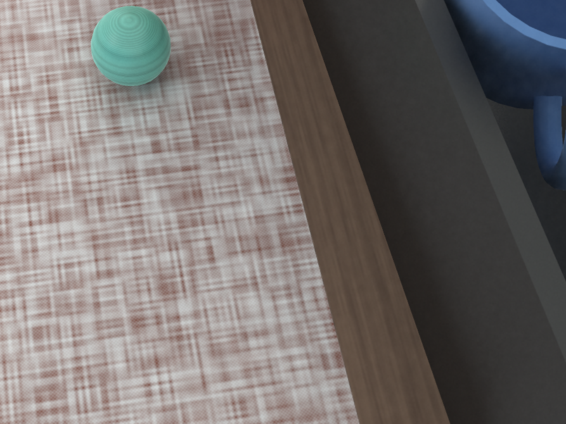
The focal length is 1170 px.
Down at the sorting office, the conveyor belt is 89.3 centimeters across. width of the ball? 3.3 centimeters
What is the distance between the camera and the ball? 48.9 centimeters
